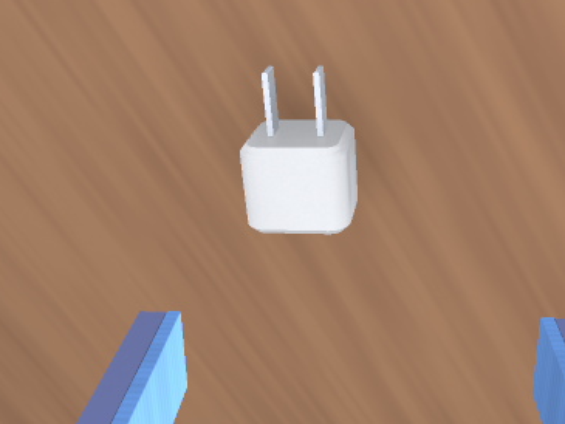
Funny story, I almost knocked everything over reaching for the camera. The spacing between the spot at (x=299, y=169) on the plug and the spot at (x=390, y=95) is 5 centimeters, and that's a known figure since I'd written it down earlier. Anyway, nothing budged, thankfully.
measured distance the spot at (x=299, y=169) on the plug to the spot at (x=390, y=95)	5 centimeters
